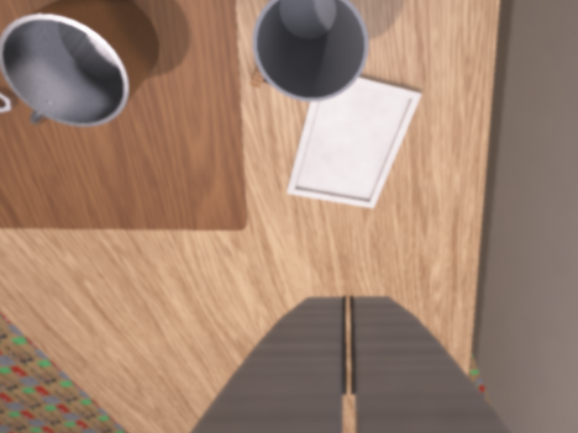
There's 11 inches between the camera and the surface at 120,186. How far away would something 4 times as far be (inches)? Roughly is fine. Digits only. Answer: 44
